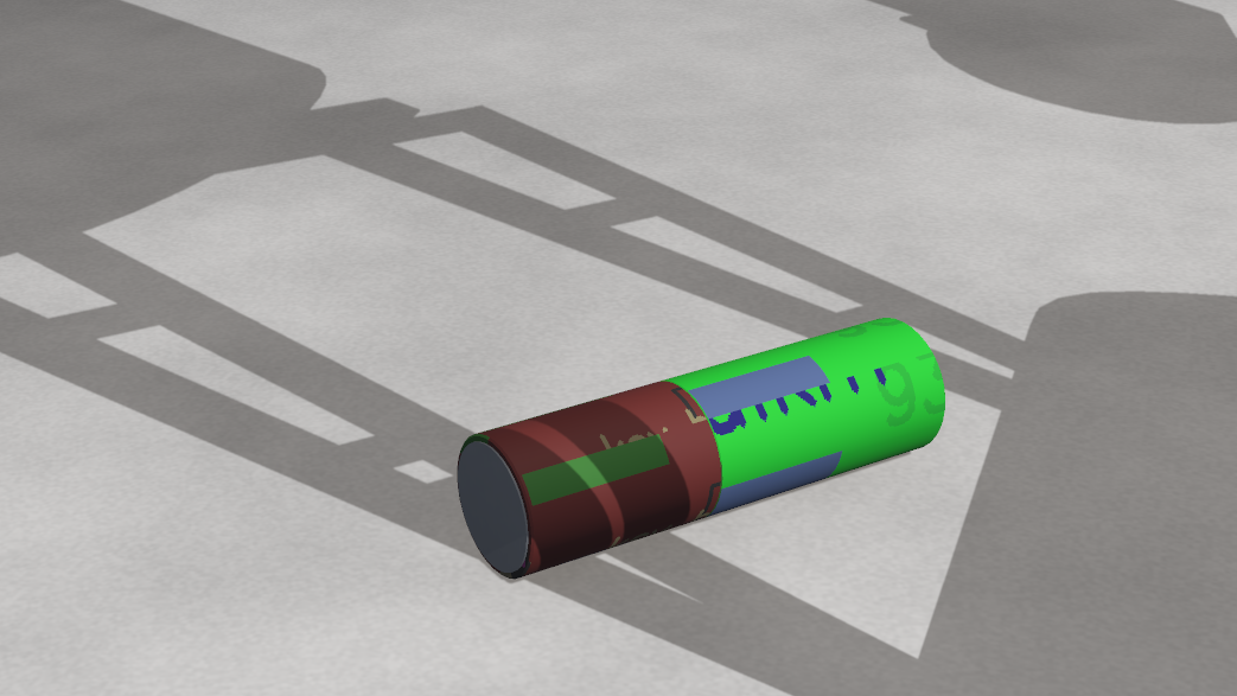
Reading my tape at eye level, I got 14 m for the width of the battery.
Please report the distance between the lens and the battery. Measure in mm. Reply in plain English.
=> I'd estimate 184 millimeters.
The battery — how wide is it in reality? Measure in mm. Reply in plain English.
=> Roughly 14 millimeters. The 14 m figure must have the wrong number or unit.
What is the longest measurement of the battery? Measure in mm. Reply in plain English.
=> Roughly 52 millimeters at its longest.
